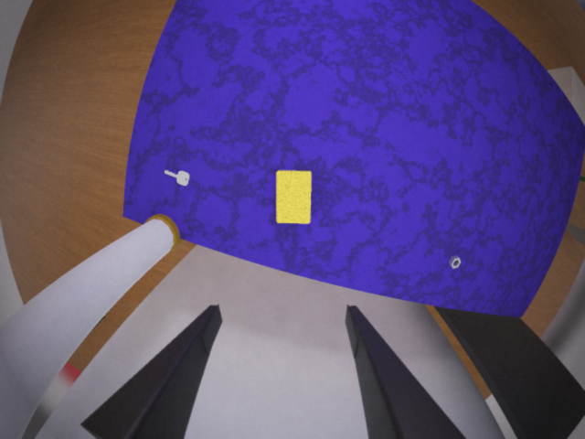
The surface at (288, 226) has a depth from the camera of 448 mm.
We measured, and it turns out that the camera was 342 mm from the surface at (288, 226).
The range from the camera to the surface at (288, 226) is 342 mm.
